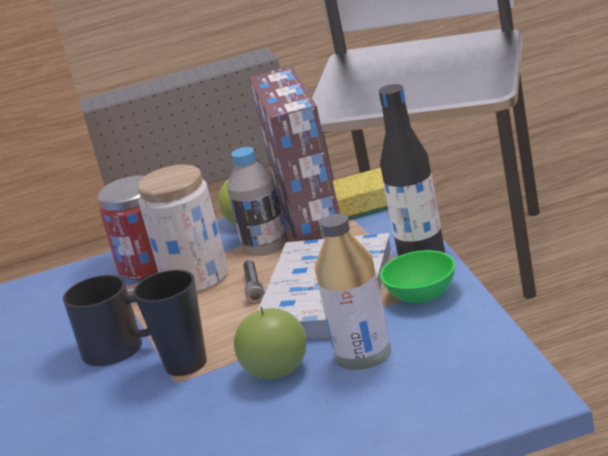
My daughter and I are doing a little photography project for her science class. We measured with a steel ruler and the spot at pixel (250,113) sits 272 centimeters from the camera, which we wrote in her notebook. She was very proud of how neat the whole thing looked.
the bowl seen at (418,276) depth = 121 centimeters
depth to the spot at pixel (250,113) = 272 centimeters
